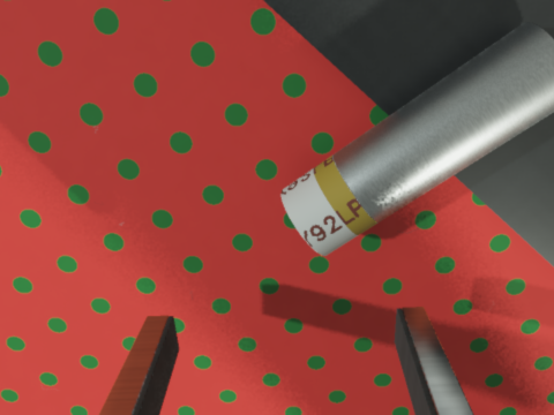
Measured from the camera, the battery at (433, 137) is 11 cm away.
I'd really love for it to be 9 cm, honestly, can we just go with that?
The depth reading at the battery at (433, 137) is 11 cm.
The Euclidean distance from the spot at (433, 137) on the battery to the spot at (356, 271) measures 6 cm.
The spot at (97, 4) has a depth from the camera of 12 cm.
